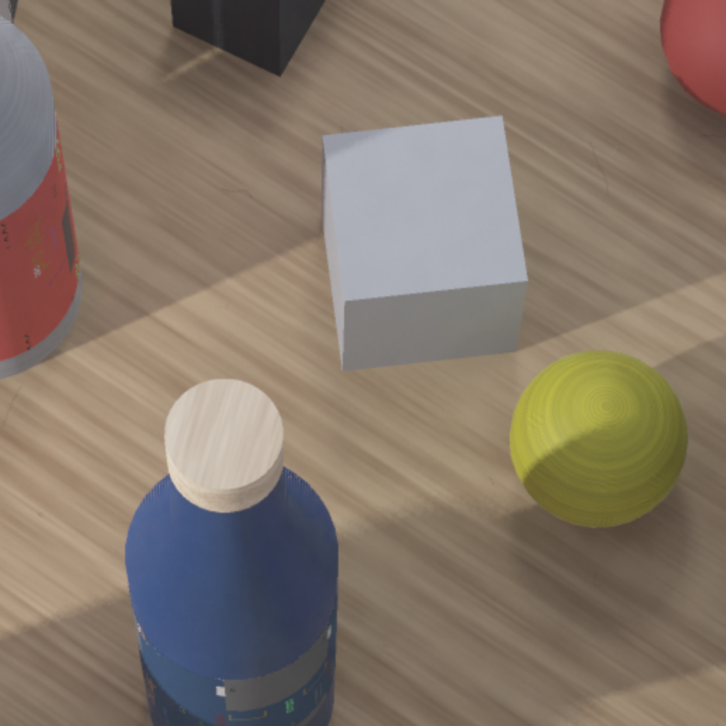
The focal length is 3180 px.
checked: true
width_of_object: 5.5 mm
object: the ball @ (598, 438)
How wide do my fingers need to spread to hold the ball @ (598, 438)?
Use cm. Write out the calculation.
5.5 mm can't be right, so I'll go by the picture.
Distance: about 100.5 cm
Edge pixels: (536, 501), (660, 377)
Span in pixels = sqrt((660 - 536)^2 + (501 - 377)^2) = 175 px
Real span = distance * span in pixels / focal length = 100.5 * 175 / 3180 = 5.5 cm
